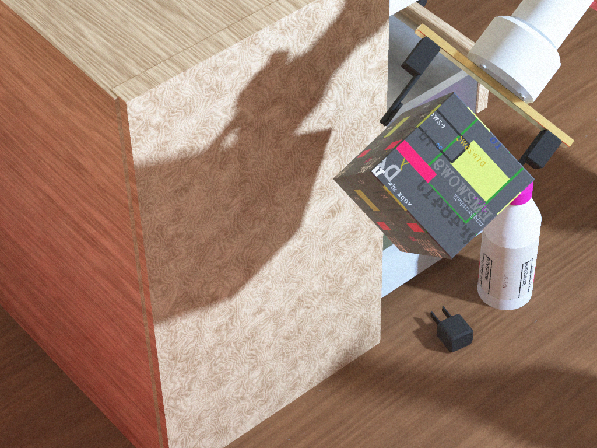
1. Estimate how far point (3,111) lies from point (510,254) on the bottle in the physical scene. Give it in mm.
About 485mm, straight-line.
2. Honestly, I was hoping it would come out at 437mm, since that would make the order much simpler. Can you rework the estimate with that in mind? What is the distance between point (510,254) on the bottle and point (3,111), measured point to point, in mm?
My estimate is 485mm.
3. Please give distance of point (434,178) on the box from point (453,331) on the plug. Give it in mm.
Close to 492mm.
